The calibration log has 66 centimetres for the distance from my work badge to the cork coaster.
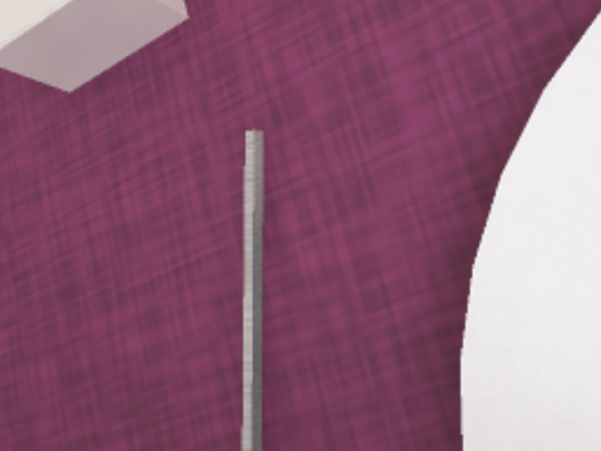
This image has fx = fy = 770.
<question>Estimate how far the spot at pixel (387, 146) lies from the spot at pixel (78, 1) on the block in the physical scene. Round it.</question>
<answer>8 centimetres</answer>
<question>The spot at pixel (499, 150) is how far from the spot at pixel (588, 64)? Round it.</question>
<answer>3 centimetres</answer>
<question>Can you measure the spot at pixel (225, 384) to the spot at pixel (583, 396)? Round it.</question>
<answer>8 centimetres</answer>
